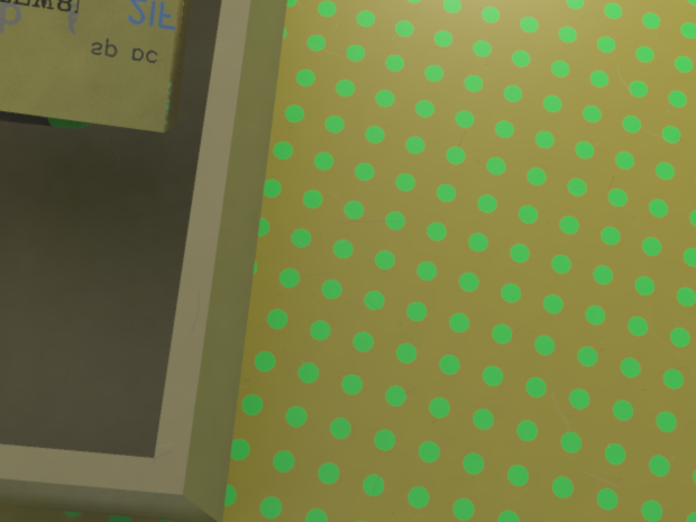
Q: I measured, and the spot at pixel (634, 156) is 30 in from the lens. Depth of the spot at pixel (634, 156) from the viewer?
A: 30 in.
